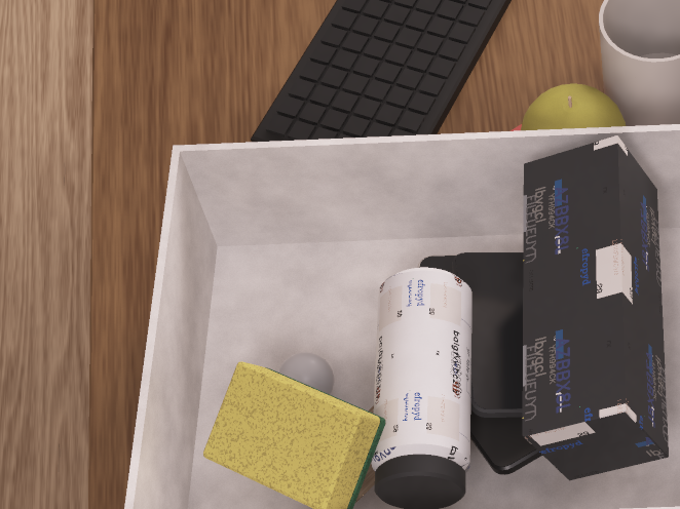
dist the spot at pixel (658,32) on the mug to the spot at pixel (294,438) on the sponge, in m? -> 0.473 meters
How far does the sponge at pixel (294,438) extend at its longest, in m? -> 0.107 meters
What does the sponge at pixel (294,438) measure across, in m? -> 0.069 meters
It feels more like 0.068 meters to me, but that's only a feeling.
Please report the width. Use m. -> 0.069 meters
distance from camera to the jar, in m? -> 1.187 meters
